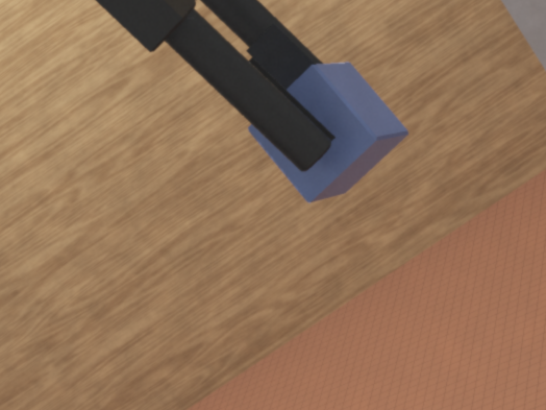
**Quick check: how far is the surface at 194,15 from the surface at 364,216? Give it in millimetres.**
3083

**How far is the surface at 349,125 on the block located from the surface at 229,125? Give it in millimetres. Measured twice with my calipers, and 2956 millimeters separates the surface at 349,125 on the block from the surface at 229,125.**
2956

